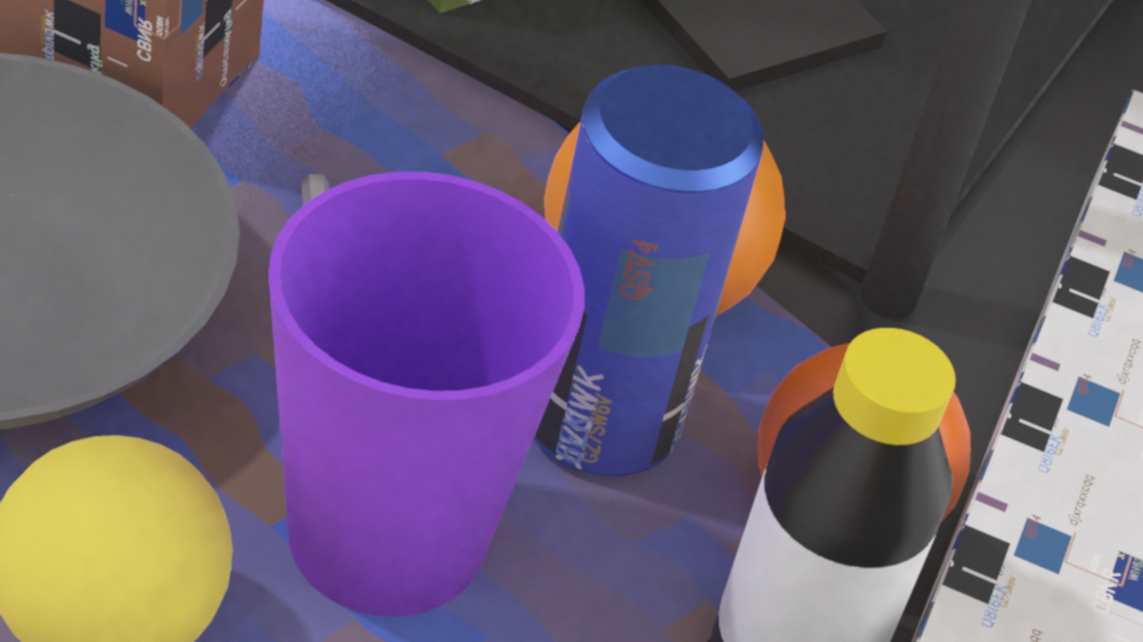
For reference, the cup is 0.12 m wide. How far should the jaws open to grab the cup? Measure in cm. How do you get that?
Real span: about 12.0 cm (from the question)
Answer: 12.0 cm
